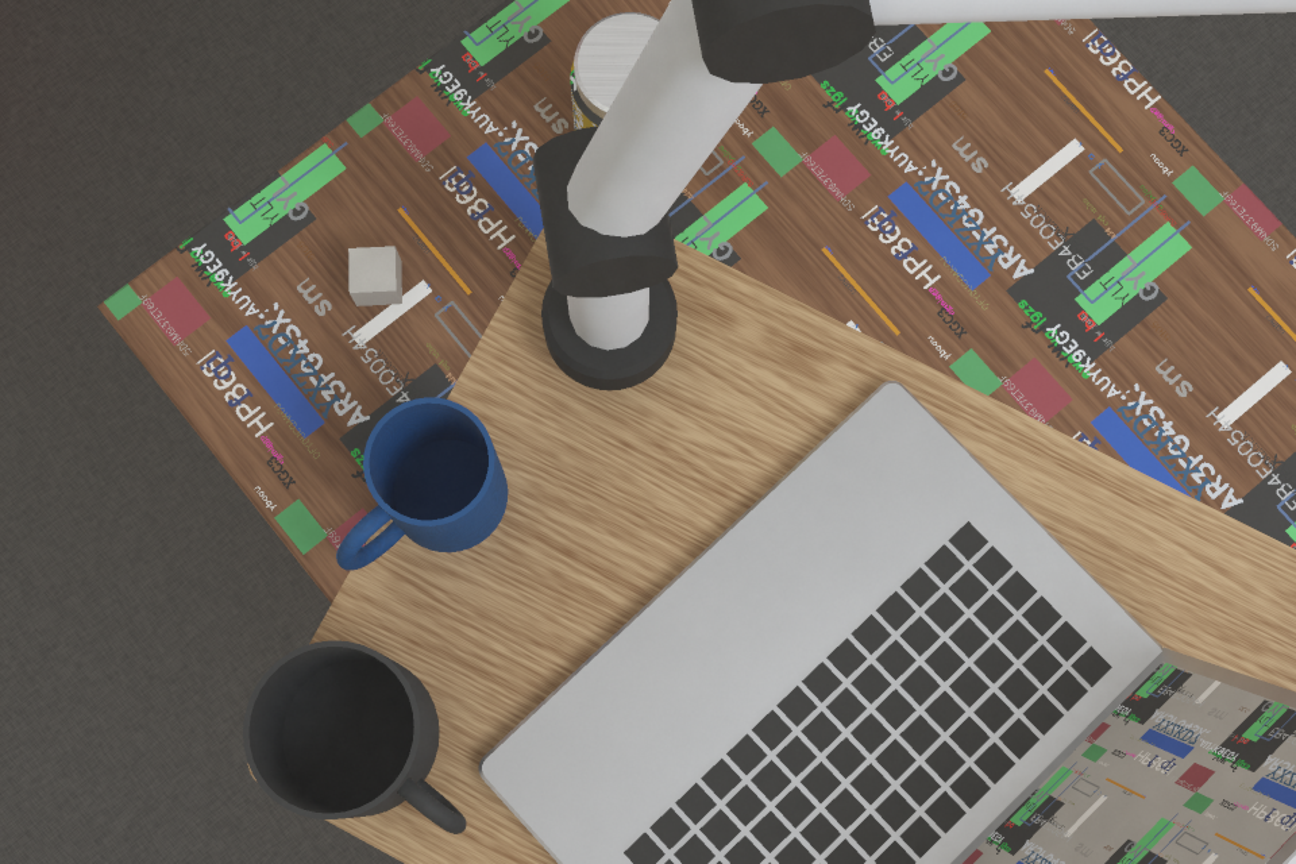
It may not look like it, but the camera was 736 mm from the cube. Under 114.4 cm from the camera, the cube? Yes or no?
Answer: Yes.
